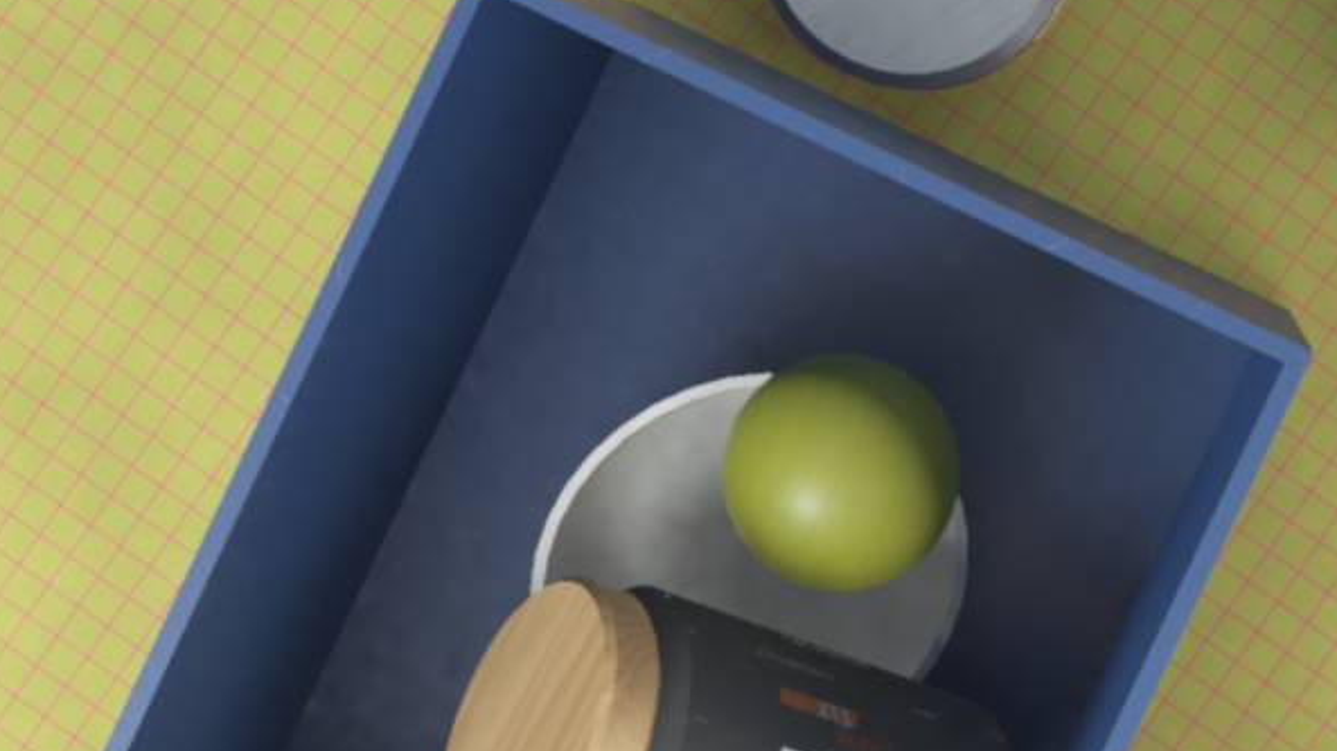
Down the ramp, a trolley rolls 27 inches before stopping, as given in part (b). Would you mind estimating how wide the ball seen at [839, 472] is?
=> 2.3 inches
